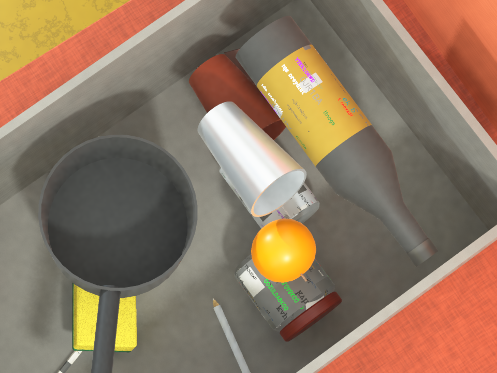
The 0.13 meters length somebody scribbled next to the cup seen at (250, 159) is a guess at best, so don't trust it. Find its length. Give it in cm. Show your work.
Distance ≈ 135.8 cm
Edges: (203, 117), (287, 201)
Apparent span = √((287 - 203)² + (201 - 117)²) = 119 px
Focal length ≈ 1250 px
True span = distance · apparent span / focal length = 135.8 · 119 / 1250 = 12.9 cm
